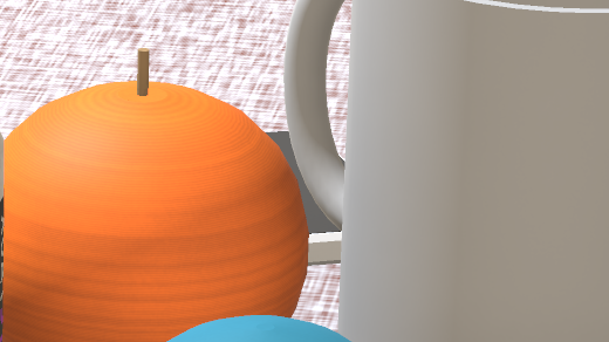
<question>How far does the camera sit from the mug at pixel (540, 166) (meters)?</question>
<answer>The camera is separated from the mug at pixel (540, 166) by 0.842 metres.</answer>
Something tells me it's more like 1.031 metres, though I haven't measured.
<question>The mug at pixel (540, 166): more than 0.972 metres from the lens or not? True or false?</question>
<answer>false</answer>
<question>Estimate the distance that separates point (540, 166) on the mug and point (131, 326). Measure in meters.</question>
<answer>The straight-line distance between point (540, 166) on the mug and point (131, 326) is 0.093 metres.</answer>
